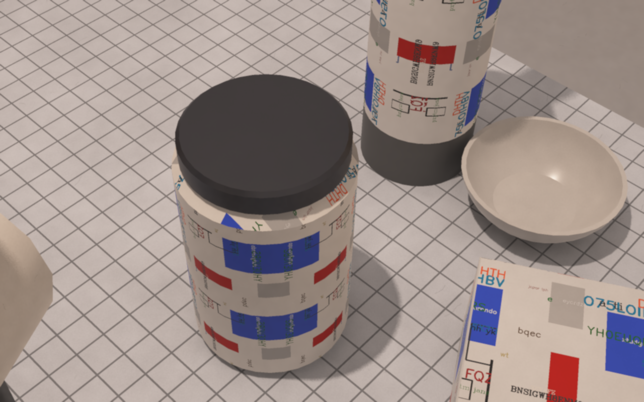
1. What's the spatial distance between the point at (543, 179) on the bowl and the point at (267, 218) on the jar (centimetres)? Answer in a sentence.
A string stretched from the point at (543, 179) on the bowl to the point at (267, 218) on the jar would measure 26.3 centimeters.
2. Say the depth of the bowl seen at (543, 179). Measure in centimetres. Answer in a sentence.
Seen from the camera, the bowl seen at (543, 179) lies at a depth of 57.3 centimeters.
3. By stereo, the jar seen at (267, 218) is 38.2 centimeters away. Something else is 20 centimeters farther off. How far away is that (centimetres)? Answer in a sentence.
That comes to 58.2 centimeters.
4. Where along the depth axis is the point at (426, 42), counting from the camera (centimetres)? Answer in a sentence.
The point at (426, 42) has a depth from the camera of 48.9 centimeters.
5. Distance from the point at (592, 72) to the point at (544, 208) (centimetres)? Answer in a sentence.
A straight line from the point at (544, 208) to the point at (592, 72) would be 159.1 centimeters long.
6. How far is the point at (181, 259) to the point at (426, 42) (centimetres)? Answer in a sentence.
The vector from the point at (181, 259) to the point at (426, 42) has a length of 20.1 centimeters.
